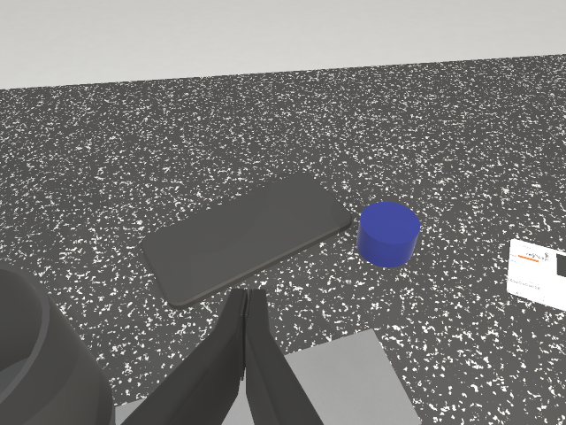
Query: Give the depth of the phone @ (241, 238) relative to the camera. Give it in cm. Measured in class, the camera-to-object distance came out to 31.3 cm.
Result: 31.3 cm
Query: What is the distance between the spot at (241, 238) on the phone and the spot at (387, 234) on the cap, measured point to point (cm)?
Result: approximately 10.6 cm
